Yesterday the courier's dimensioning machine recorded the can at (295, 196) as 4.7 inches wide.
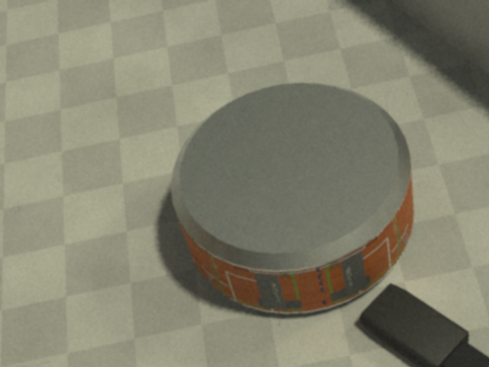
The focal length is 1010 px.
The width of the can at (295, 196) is 4.7 inches.
